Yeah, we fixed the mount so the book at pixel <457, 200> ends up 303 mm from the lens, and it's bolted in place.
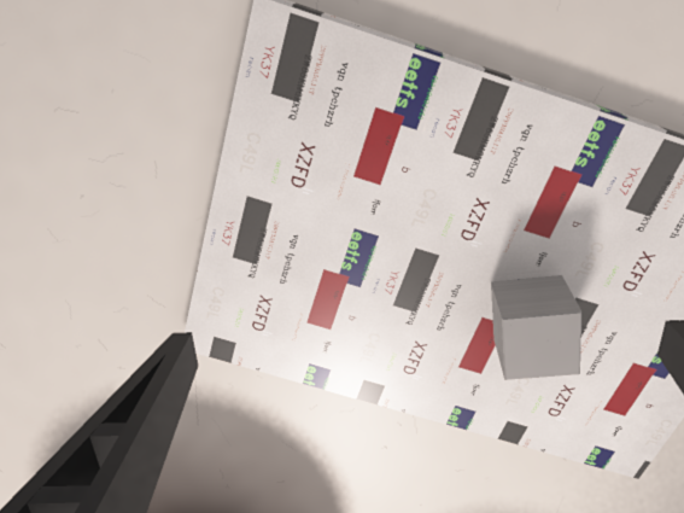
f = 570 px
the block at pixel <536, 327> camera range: 288 mm
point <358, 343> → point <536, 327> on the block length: 110 mm
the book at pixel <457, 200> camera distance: 303 mm
